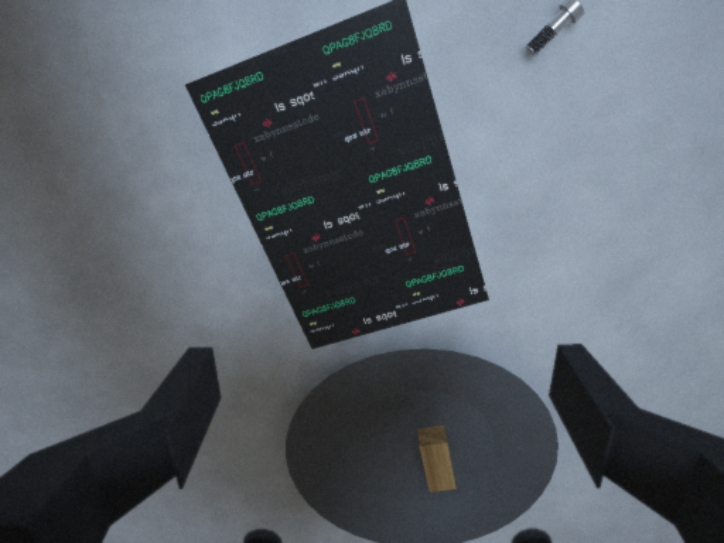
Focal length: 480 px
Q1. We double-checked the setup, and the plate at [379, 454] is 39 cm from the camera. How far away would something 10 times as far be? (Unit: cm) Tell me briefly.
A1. It works out to 390 centimetres.

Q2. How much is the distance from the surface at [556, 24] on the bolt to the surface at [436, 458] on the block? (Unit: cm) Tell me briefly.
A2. 29.5 centimetres

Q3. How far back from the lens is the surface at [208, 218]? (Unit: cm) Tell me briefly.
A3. The depth is 31 centimetres.

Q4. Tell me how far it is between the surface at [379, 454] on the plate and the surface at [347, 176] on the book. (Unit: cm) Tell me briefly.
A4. 23.8 centimetres

